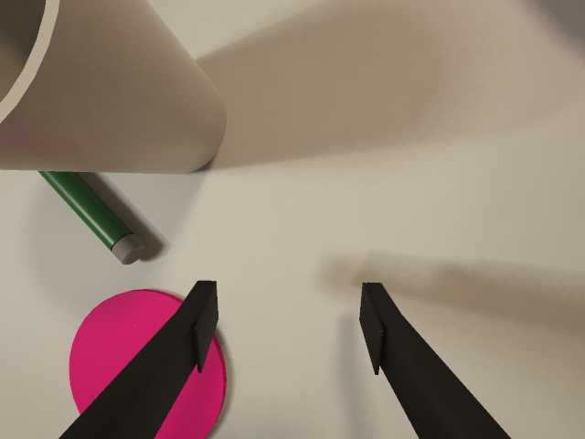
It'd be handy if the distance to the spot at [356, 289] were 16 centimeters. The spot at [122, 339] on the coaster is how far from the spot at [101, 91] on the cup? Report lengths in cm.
13.9
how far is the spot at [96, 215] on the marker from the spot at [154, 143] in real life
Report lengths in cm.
7.7
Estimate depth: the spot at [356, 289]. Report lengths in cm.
16.6
